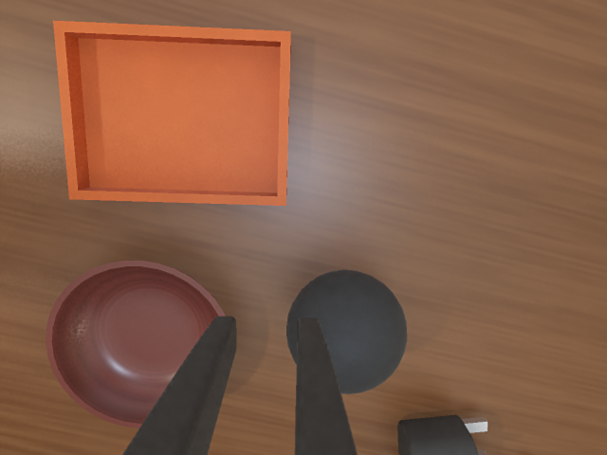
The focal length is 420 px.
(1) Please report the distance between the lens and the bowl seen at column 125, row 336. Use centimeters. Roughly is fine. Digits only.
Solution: 22
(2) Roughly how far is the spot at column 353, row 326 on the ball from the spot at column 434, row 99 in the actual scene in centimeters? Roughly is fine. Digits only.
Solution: 12
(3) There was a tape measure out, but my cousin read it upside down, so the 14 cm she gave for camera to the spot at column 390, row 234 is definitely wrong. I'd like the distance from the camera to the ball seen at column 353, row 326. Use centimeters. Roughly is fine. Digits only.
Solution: 17
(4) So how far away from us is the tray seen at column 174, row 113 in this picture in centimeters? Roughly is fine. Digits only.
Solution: 20
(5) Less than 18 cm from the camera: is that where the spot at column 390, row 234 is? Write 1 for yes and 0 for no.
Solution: 0
